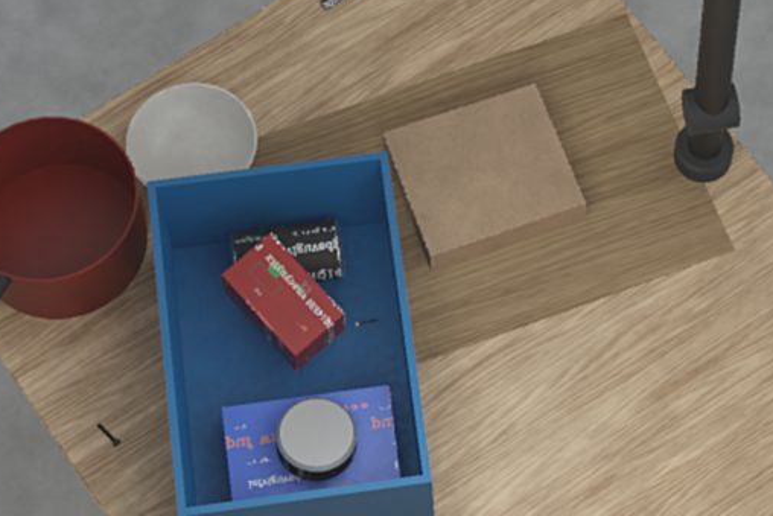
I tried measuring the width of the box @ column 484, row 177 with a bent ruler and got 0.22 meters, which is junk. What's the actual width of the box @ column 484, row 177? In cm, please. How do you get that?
Distance from the camera ~ 301.4 cm
Edges: (405, 203), (562, 149)
Size in the image = sqrt((562 - 405)**2 + (203 - 149)**2) = 166 px
Focal length ~ 2660 px
Real size = distance from the camera * size in the image / focal length = 301.4 * 166 / 2660 = 18.8 cm
